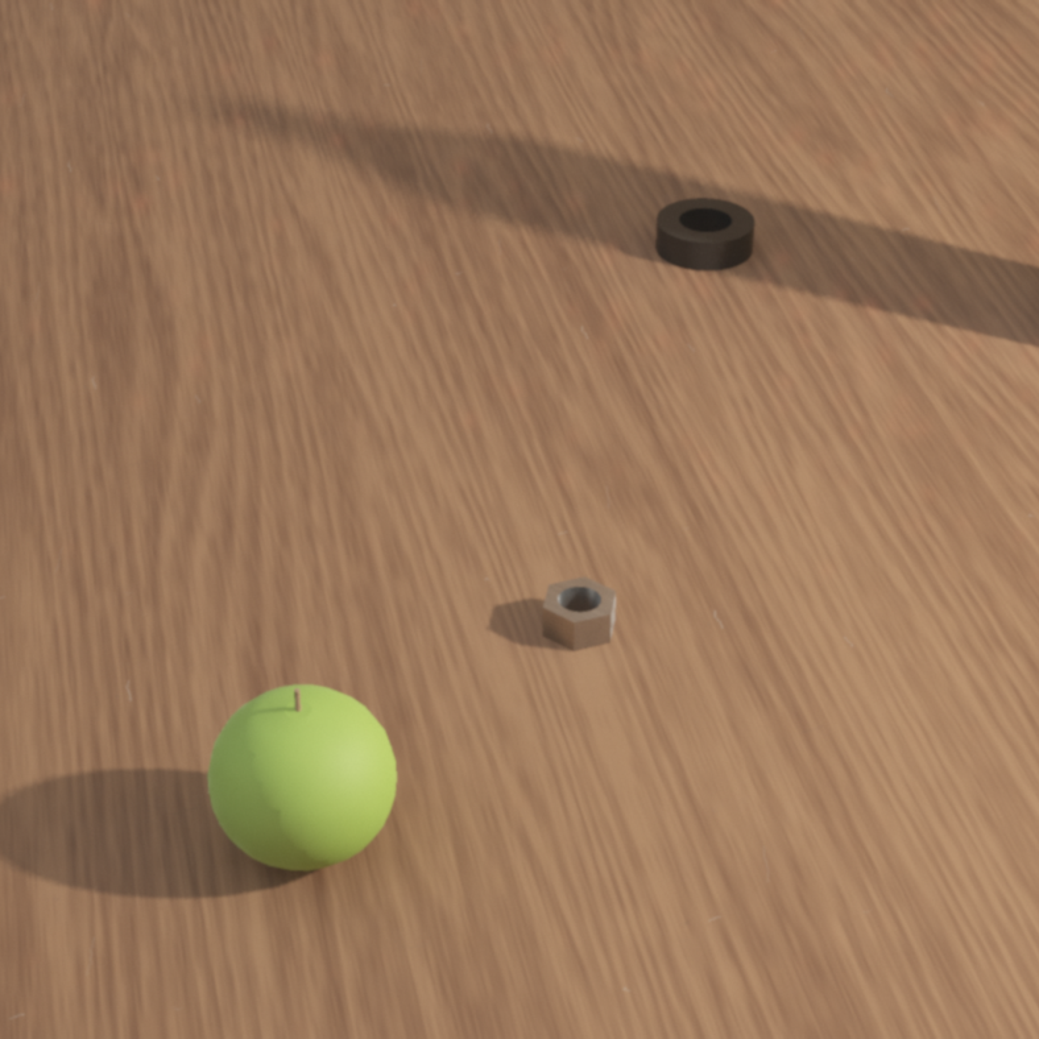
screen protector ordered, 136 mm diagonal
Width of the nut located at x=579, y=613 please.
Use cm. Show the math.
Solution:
Depth ≈ 109.1 cm
Edges: (543, 613), (615, 613)
Size in the image = 615 - 543 = 72 px
Focal length ≈ 2350 px
Physical size = depth * size in the image / focal length = 109.1 * 72 / 2350 = 3.3 cm
